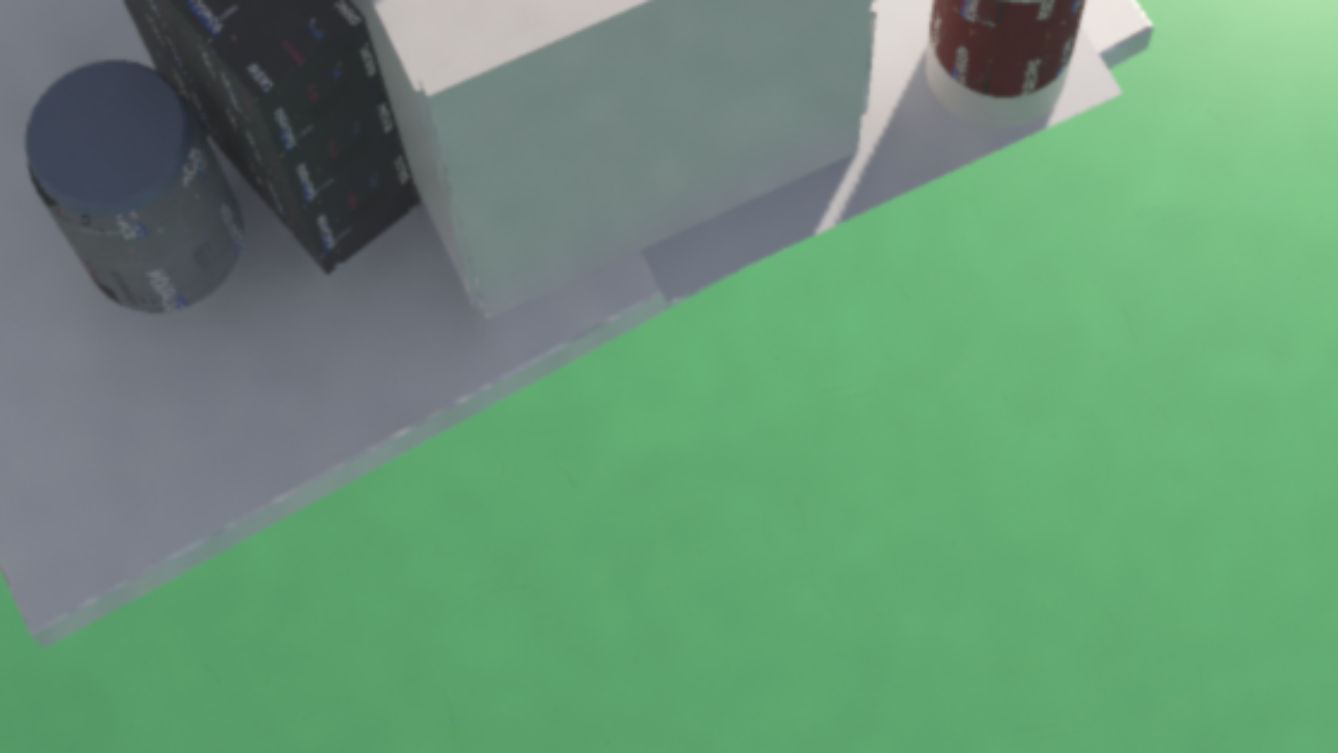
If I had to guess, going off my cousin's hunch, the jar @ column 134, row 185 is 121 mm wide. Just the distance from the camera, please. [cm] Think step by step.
Actual size: about 7.9 cm
Edge pixels: (58, 224), (212, 147)
Size in pixels = sqrt((212 - 58)^2 + (224 - 147)^2) = 172 px
Focal length: about 2670 px
Distance from the camera = focal length * actual size / size in pixels = 2670 * 7.9 / 172 = 122.6 cm
